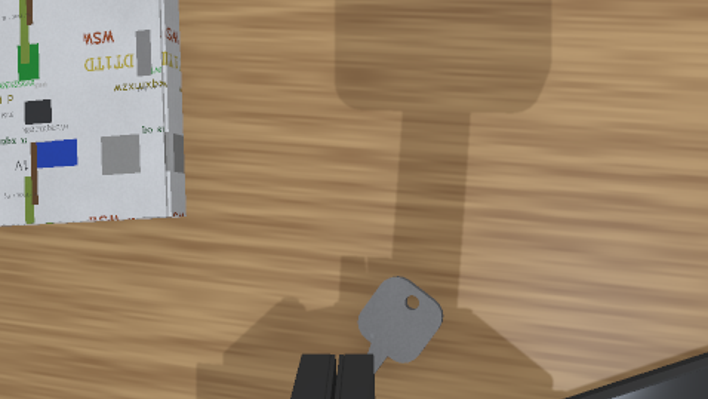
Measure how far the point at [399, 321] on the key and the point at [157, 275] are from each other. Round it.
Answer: 8 centimetres
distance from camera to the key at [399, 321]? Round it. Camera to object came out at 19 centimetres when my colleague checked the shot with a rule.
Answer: 19 centimetres
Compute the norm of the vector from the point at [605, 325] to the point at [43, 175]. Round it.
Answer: 17 centimetres
